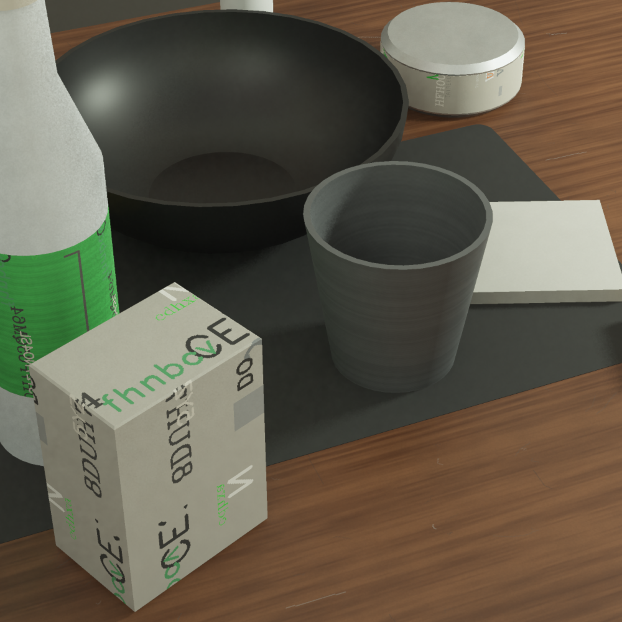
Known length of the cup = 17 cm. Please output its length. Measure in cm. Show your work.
Physical span ≈ 17.0 cm (from the question)
No estimate is needed, so the answer is 17.0 cm.
